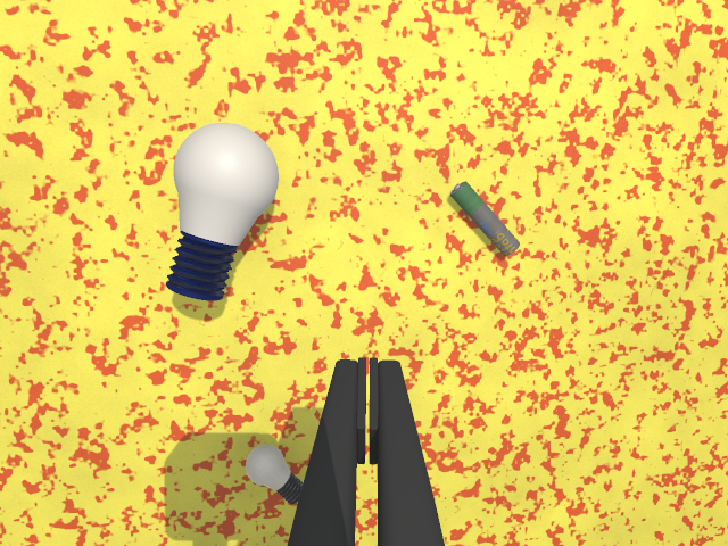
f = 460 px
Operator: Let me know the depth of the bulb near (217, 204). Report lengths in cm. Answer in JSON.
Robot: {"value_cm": 18.7}
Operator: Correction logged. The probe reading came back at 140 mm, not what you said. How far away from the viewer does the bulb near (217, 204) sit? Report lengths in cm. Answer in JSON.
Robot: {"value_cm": 14}
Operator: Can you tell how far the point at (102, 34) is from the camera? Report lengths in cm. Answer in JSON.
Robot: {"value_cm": 15.6}
